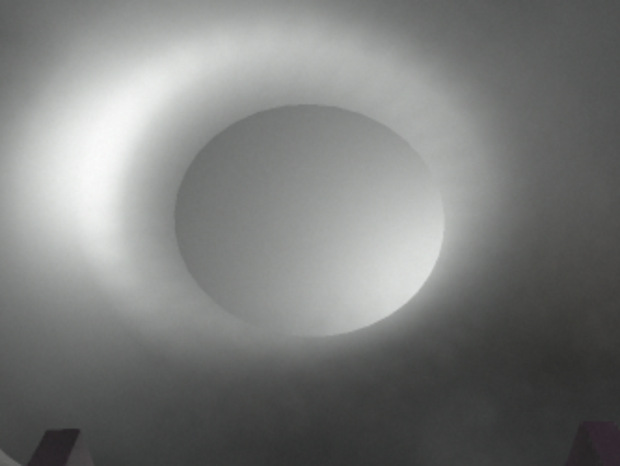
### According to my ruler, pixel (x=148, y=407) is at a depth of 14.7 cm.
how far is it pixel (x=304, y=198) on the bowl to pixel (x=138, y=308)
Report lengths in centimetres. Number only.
5.1

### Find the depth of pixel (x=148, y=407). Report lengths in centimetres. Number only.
14.7

